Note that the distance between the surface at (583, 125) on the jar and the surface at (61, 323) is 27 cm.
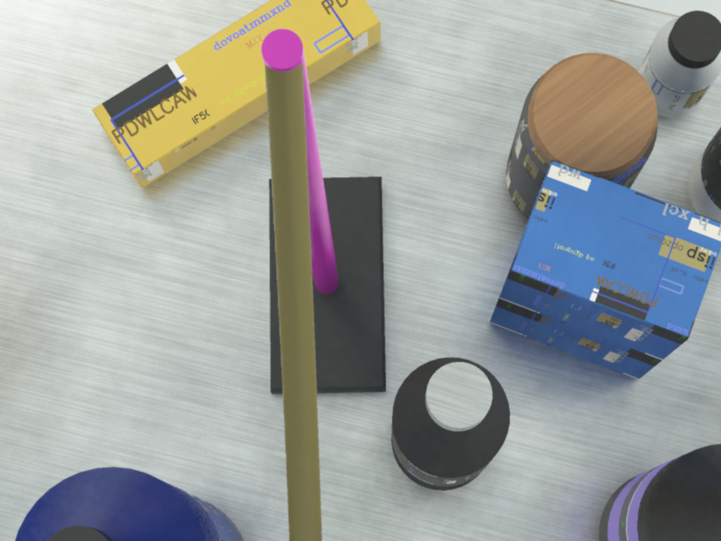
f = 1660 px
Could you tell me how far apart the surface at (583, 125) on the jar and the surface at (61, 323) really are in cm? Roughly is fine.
27 cm
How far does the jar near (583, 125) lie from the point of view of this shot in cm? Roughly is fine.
69 cm
